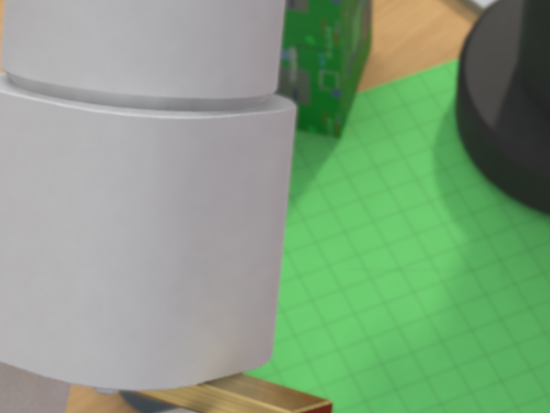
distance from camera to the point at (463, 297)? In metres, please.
0.889 metres.
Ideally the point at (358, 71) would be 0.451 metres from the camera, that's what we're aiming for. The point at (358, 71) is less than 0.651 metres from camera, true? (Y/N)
N
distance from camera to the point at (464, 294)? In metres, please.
Approximately 0.89 metres.
